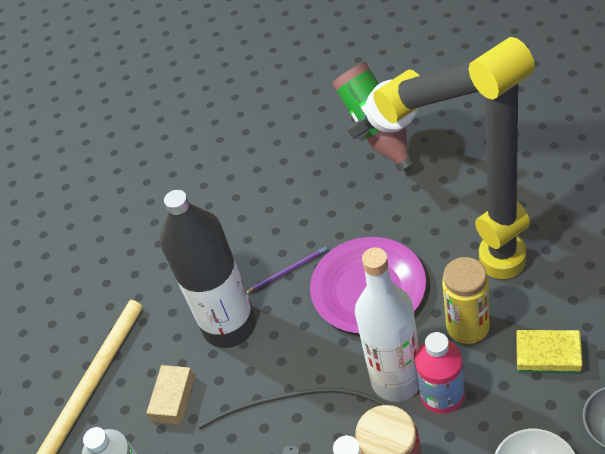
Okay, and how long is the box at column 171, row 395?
0.08 m.
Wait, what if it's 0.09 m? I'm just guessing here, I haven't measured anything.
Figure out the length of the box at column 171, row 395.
0.08 m.
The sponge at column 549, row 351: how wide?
0.06 m.
